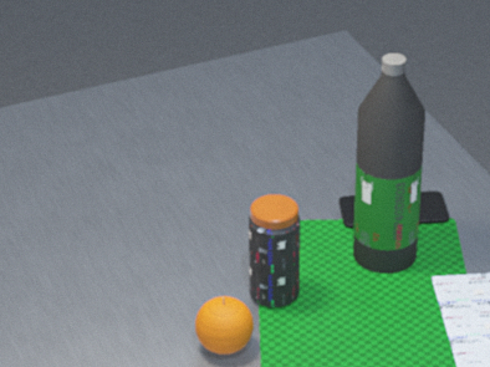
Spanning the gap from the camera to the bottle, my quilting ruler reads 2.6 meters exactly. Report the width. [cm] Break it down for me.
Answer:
Depth ≈ 260.0 cm (from the question)
Edge pixels: (356, 162), (422, 164)
Size in the image = √((422 − 356)² + (164 − 162)²) = 66 px
Focal length ≈ 1620 px
True size = depth × size in the image / focal length = 260.0 × 66 / 1620 = 10.6 cm
